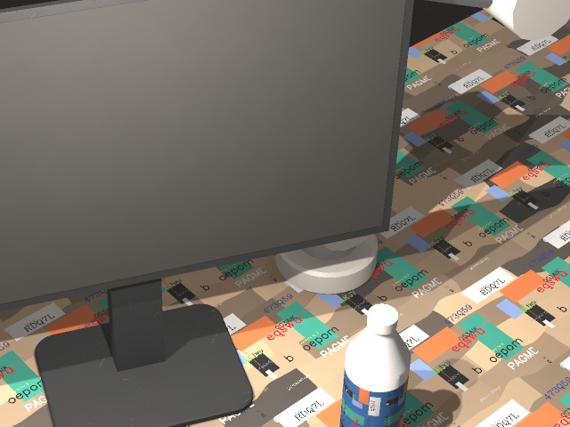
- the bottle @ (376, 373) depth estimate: 131.2 cm
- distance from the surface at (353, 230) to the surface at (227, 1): 34.6 cm
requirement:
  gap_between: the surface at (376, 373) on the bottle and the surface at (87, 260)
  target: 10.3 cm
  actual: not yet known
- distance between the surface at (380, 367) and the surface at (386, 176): 21.2 cm
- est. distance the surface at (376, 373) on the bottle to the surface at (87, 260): 31.2 cm
